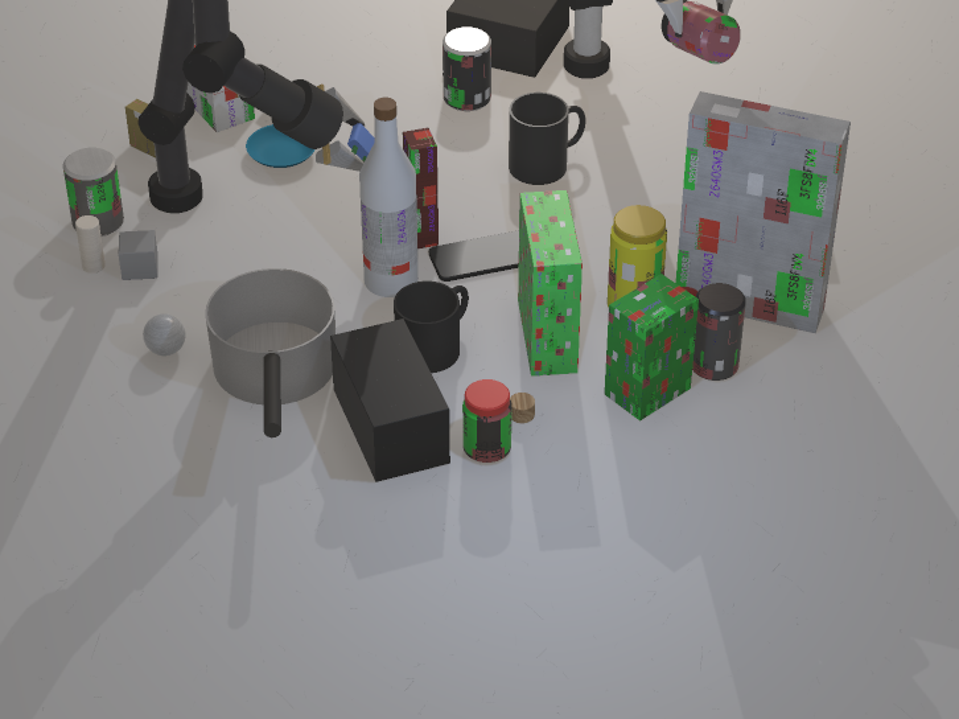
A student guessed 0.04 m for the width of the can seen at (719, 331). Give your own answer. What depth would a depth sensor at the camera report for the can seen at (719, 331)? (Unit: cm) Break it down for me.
Actual size ≈ 5.9 cm
Edge pixels: (697, 330), (742, 333)
Apparent size = sqrt((742 - 697)^2 + (333 - 330)^2) = 45 px
Focal length ≈ 2200 px
Depth = focal length * actual size / apparent size = 2200 * 5.9 / 45 = 288.4 cm
